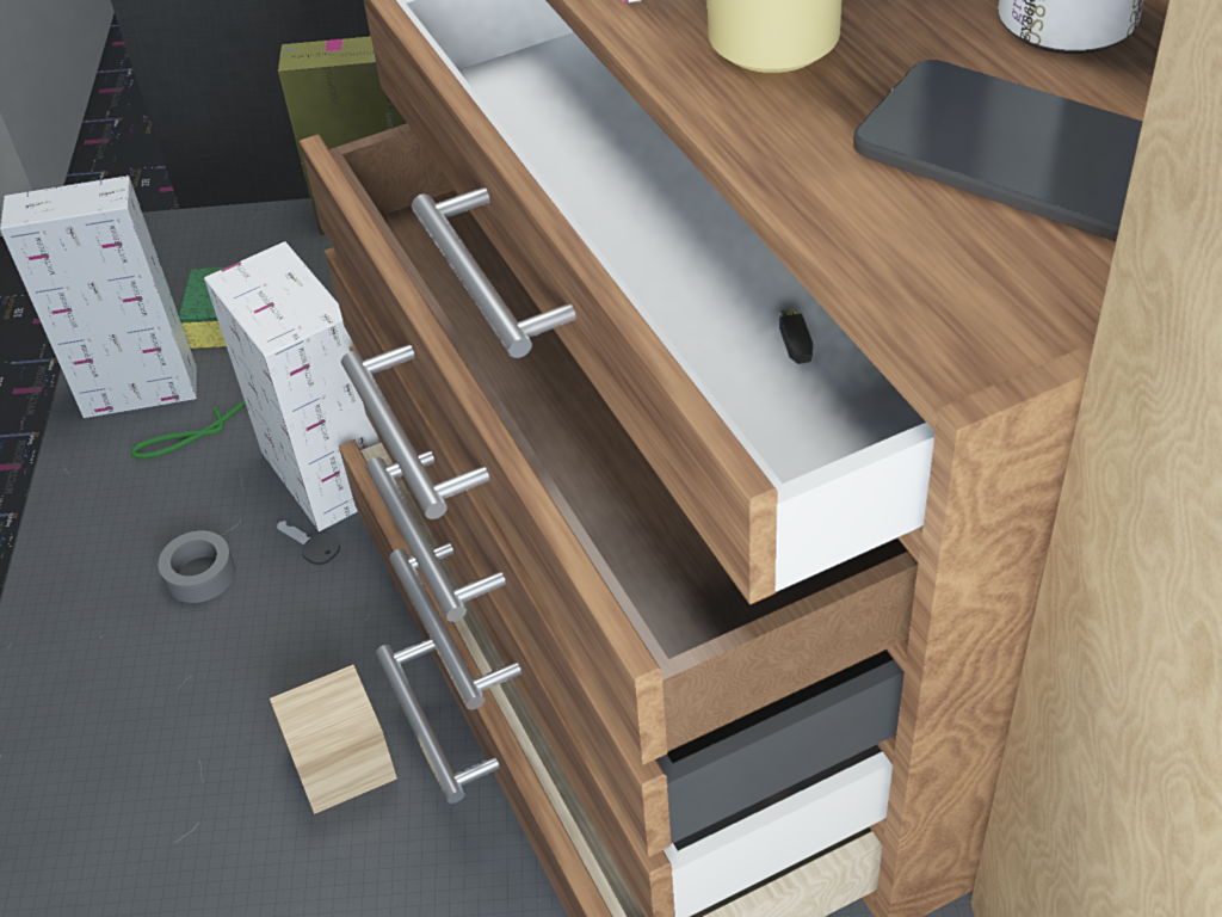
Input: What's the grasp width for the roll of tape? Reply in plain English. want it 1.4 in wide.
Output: I'd put it at 1.8 in.
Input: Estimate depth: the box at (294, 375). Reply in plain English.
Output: The camera is 40.3 in from the box at (294, 375).
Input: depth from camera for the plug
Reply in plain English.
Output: Maybe 28.8 in.
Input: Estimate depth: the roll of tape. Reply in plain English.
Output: It's about 42.4 in away.
